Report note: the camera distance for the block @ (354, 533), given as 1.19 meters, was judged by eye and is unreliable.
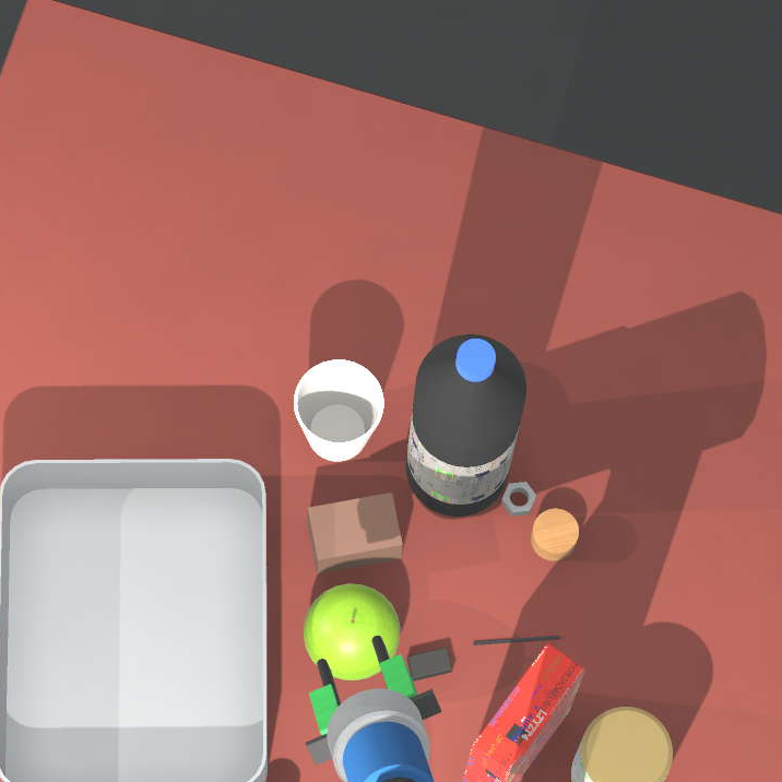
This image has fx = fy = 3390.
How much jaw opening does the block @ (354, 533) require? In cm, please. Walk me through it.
Depth ≈ 282.7 cm
Edges: (311, 541), (397, 525)
Span in pixels = √((397 - 311)² + (541 - 525)²) = 87 px
True span = depth × span in pixels / focal length = 282.7 × 87 / 3390 = 7.3 cm
